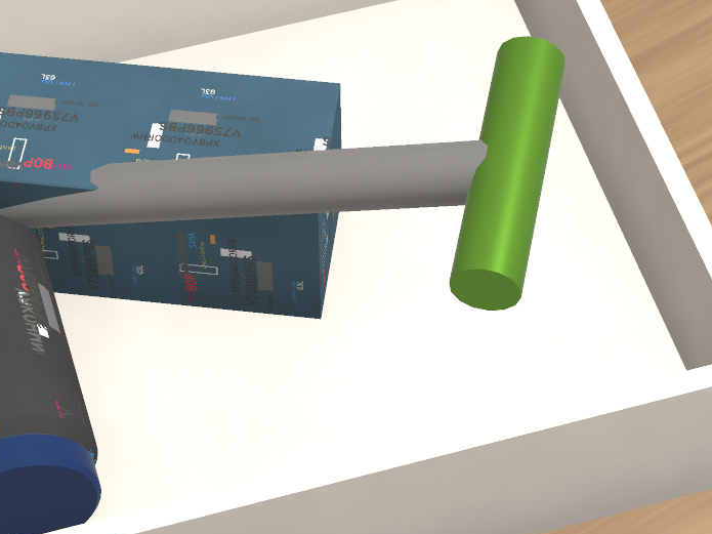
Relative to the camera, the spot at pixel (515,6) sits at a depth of 1.163m.
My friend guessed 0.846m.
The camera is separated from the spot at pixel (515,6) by 1.163m.
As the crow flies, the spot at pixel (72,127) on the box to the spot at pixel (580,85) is 0.225m.
